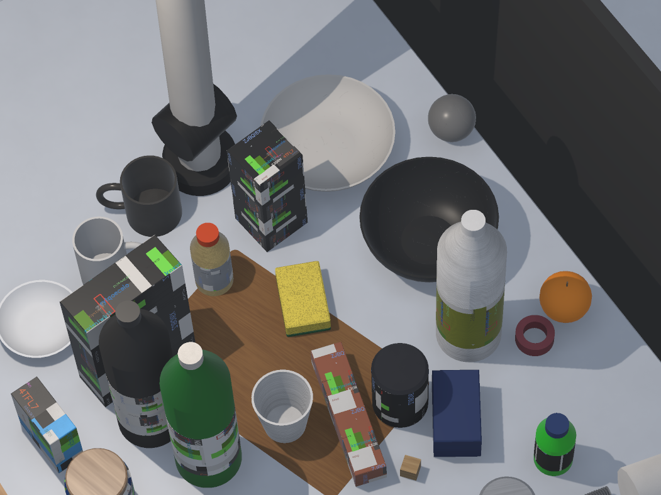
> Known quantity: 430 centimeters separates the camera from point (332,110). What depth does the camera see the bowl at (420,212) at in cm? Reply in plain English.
Relative to the camera, the bowl at (420,212) sits at a depth of 420 centimeters.
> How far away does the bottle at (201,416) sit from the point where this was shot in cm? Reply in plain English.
In camera coordinates, the bottle at (201,416) has a depth of 375 centimeters.
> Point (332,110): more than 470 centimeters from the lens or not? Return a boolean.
false
